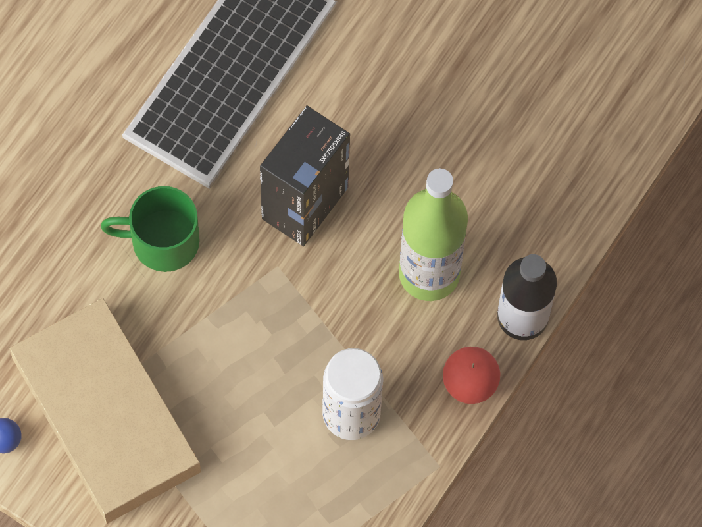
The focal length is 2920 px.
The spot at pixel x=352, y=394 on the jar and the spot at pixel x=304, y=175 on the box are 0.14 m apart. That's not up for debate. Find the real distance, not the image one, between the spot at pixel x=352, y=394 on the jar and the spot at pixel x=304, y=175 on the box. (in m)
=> 0.14 m.
